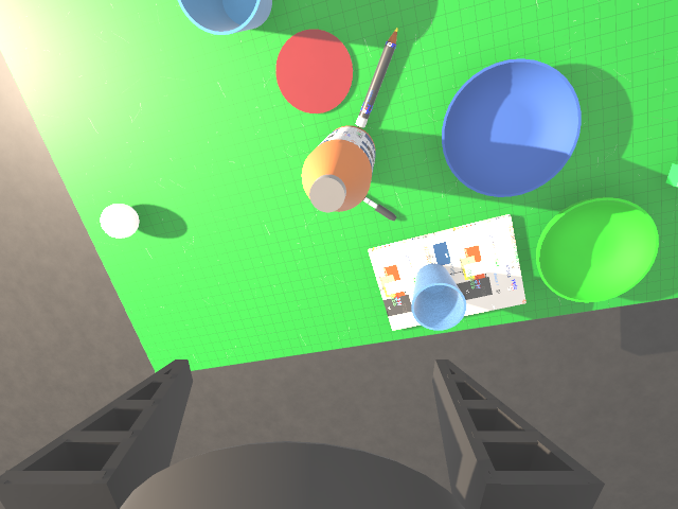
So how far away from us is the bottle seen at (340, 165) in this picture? 15.3 inches
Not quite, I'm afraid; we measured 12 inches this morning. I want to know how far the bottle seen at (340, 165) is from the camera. 12 inches
